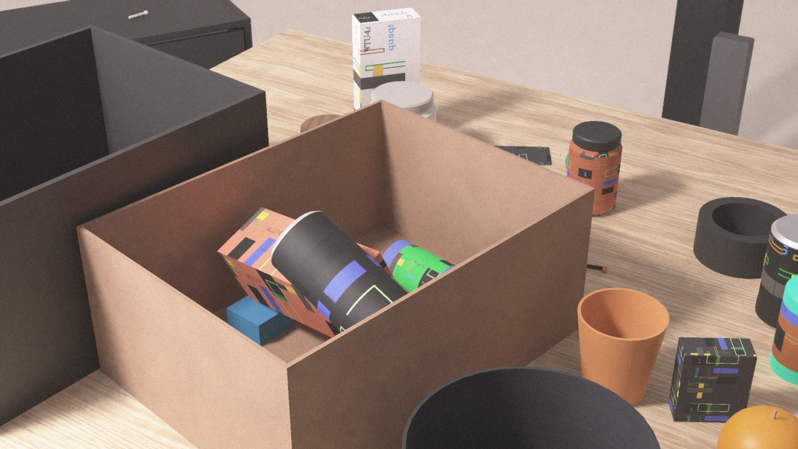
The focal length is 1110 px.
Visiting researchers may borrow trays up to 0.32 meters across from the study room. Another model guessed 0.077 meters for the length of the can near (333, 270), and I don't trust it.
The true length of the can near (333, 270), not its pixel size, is 0.11 meters.
